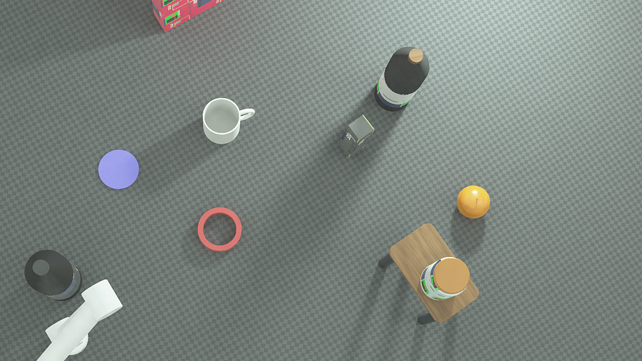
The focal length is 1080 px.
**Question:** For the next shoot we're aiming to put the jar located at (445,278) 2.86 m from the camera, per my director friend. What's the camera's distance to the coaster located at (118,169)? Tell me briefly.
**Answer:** The depth of the coaster located at (118,169) is 2.47 m.

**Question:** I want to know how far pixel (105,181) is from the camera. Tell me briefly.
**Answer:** Relative to the camera, pixel (105,181) sits at a depth of 2.46 m.

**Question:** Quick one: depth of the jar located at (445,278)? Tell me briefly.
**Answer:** The jar located at (445,278) sits 2.17 m from the camera.

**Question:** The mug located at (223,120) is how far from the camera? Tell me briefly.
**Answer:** The camera sees the mug located at (223,120) at a depth of 2.52 m.

